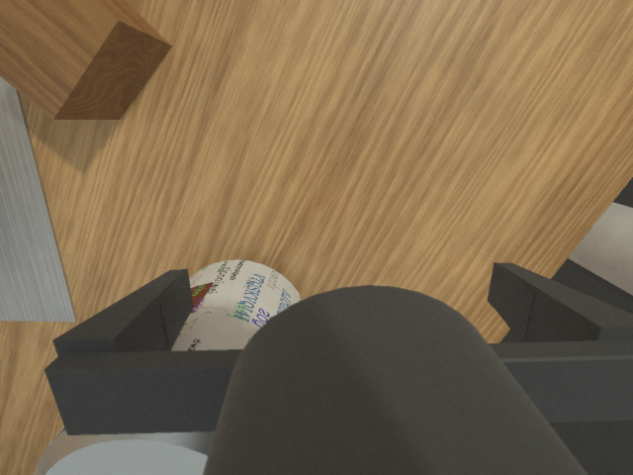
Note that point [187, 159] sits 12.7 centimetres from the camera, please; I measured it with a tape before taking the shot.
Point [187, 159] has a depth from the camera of 12.7 centimetres.
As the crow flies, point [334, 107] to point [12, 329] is 16.8 centimetres.
